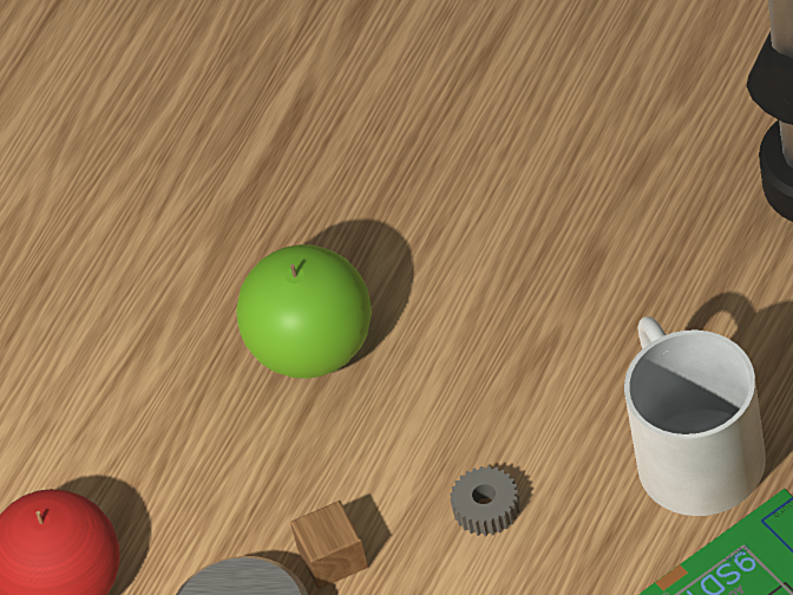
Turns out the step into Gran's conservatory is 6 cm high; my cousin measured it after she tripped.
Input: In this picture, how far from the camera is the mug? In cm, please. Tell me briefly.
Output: Looks like 332 cm.
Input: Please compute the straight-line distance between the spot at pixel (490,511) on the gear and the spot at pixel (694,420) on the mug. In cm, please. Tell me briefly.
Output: Close to 14 cm.
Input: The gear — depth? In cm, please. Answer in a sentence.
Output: It's roughly 329 cm from the lens.
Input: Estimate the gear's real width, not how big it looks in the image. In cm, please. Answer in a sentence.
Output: I'd say 4 cm.
